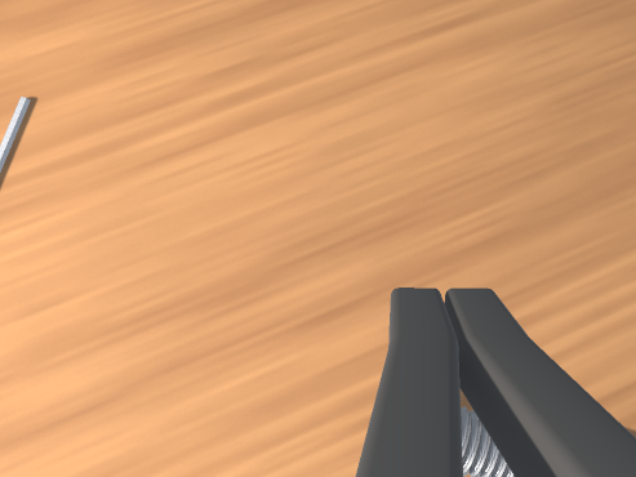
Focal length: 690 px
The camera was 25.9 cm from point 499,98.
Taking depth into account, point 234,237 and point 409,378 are 14 cm apart.
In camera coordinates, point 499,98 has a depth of 25.9 cm.
